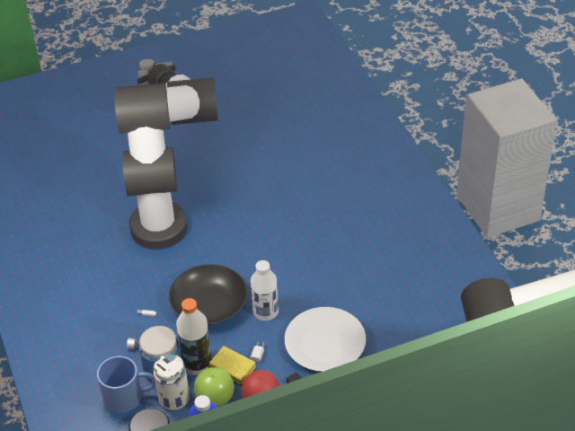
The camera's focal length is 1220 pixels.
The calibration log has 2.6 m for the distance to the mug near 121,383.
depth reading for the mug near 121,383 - 2.6 m
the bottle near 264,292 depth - 2.6 m
